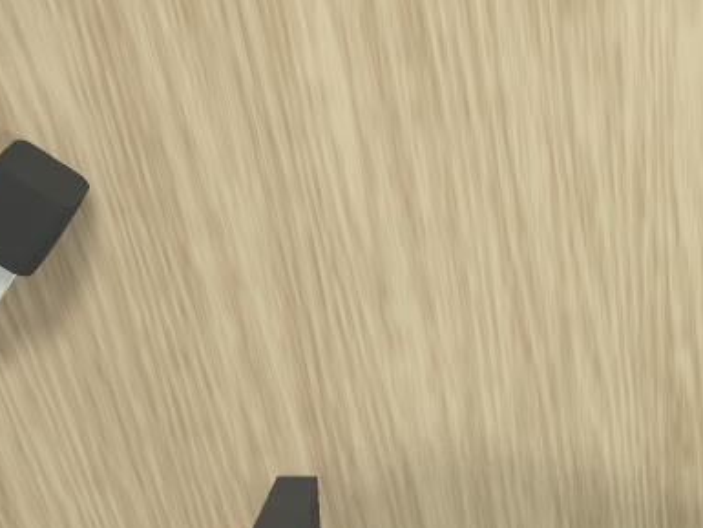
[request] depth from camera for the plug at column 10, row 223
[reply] 223 mm.
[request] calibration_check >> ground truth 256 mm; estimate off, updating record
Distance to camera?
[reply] 256 mm.
